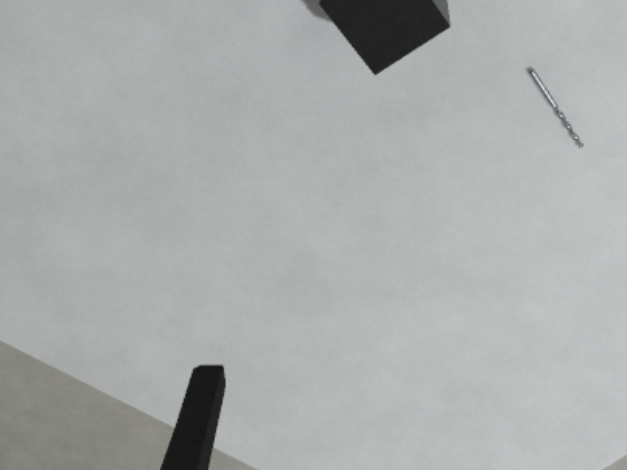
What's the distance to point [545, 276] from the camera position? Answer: 48.3 centimetres.
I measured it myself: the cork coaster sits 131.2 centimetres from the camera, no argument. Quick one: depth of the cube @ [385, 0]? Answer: 34.4 centimetres.
